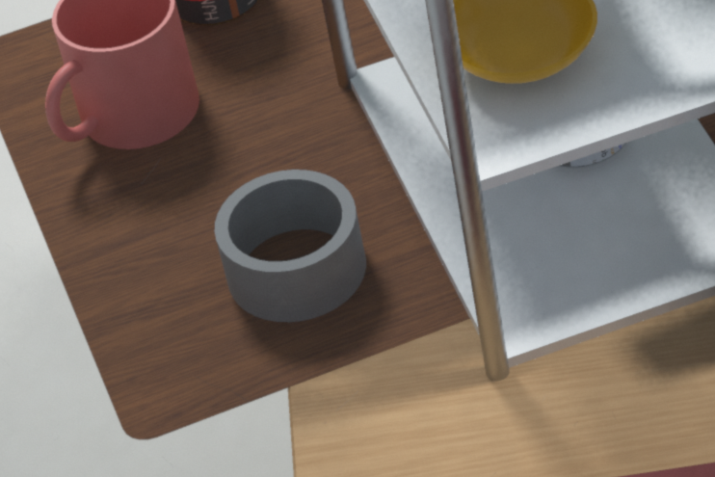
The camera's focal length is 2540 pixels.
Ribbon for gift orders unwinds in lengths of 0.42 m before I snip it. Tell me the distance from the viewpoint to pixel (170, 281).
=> It's 1.71 m away.
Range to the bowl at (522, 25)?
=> Roughly 1.58 m.
